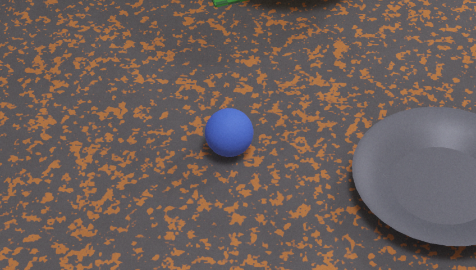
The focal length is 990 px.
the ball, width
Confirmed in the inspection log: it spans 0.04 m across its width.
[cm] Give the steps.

Real size = 4.0 cm, as given
No estimate is needed, so the answer is 4.0 cm.
